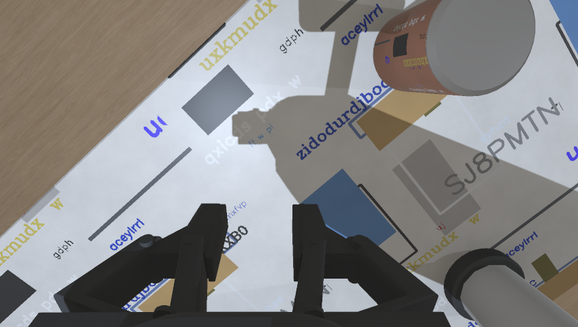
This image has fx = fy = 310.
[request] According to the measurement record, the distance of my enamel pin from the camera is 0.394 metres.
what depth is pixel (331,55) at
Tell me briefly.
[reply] 0.299 metres, roughly.
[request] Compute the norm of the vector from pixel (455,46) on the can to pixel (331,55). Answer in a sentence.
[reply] That's roughly 0.124 metres.
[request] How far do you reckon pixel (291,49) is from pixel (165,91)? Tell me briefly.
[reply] 0.127 metres or so.
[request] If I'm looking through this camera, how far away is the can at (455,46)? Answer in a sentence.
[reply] I'd say 0.198 metres.
